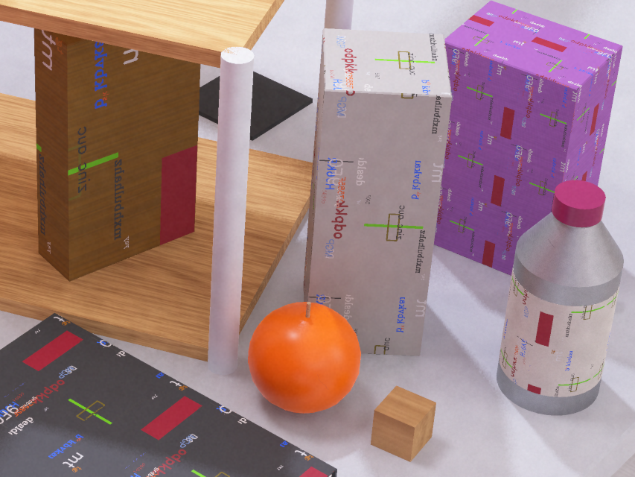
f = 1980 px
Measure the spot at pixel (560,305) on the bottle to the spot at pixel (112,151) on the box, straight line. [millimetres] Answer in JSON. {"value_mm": 297}
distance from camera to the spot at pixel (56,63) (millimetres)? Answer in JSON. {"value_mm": 1189}
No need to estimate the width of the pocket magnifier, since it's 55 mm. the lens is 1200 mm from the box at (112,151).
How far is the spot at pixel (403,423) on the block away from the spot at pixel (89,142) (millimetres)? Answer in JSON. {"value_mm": 253}
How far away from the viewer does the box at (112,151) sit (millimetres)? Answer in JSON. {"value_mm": 1200}
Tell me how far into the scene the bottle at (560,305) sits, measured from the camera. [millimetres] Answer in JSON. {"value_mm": 1130}
